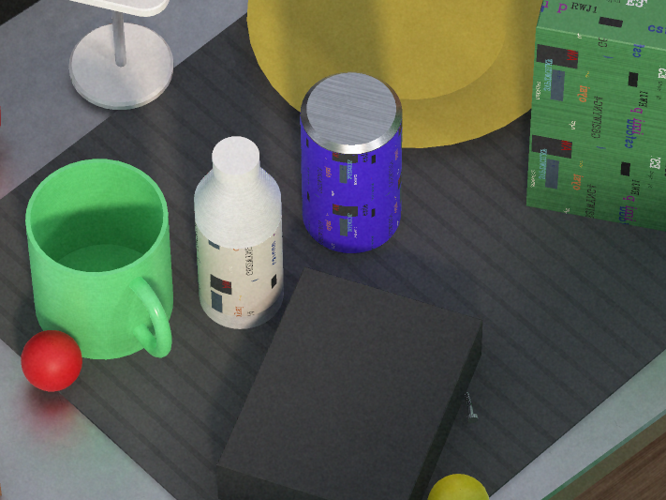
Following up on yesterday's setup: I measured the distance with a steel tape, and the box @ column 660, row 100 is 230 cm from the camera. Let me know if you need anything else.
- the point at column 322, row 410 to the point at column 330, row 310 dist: 6 cm
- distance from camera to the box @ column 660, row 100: 230 cm
